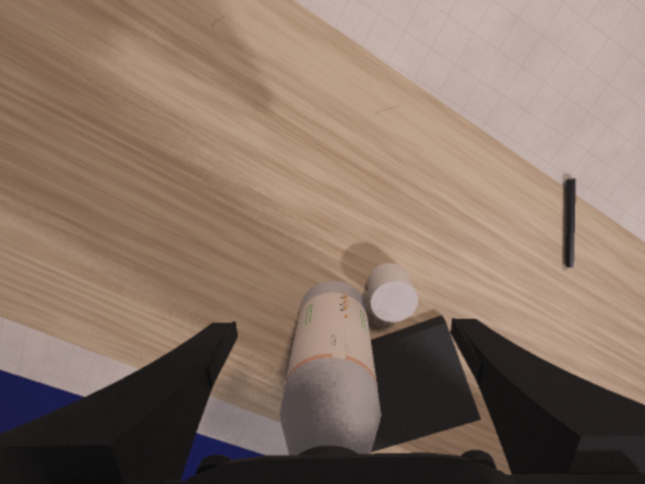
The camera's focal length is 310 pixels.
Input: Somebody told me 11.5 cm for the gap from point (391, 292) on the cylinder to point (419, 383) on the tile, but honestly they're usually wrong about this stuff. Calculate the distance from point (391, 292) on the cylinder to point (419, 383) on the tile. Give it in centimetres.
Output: about 9.3 cm
